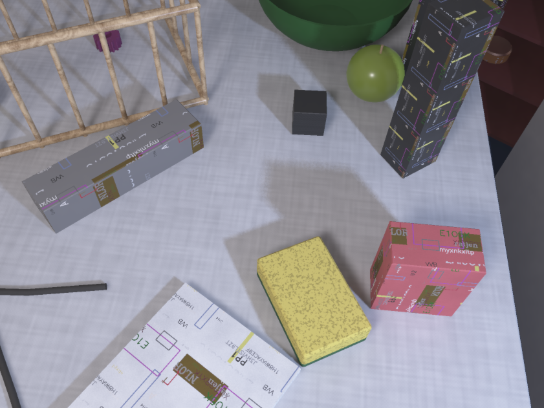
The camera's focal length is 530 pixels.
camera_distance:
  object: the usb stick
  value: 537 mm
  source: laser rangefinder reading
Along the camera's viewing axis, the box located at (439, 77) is 450 mm out.
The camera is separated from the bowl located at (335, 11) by 711 mm.
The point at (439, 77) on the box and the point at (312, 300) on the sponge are 215 mm apart.
